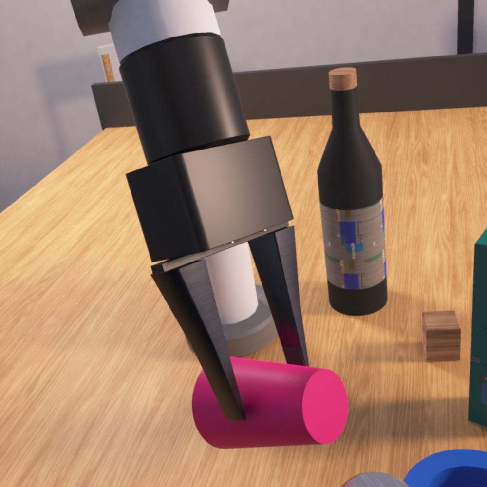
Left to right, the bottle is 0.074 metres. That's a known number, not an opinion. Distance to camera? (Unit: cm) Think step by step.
True span = 7.4 cm (as stated)
Endpoints: (318, 193), (382, 190)
Apparent span = √((382 − 318)² + (193 − 190)²) = 64 px
Focal length ≈ 640 px
Depth = focal length × true span ÷ apparent span = 640 × 7.4 ÷ 64 = 74.0 cm
